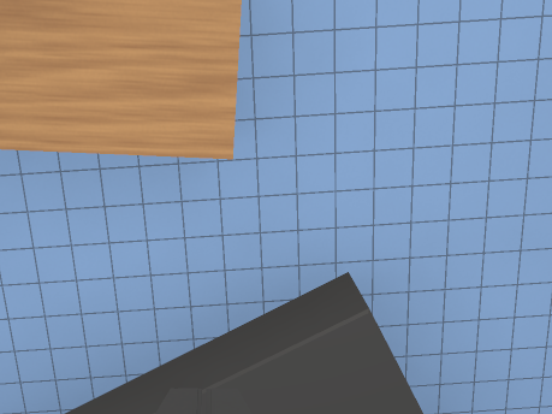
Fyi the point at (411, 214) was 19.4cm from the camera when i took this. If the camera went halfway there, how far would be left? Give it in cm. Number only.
9.7
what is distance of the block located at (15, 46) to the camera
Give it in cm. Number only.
14.1
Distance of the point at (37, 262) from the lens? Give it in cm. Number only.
18.5
